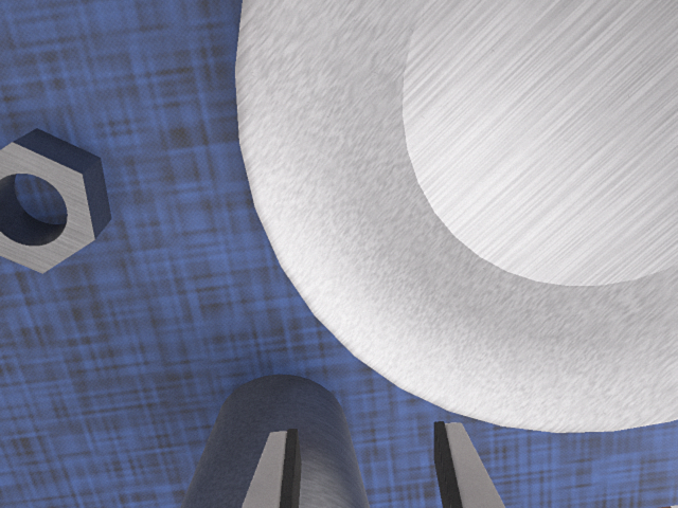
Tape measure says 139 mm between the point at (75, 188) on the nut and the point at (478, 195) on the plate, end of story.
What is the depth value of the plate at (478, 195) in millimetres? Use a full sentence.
The distance between the lens and the plate at (478, 195) is 241 mm.
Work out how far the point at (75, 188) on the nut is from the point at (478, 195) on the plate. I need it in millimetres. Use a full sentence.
From the point at (75, 188) on the nut to the point at (478, 195) on the plate it is 139 mm.
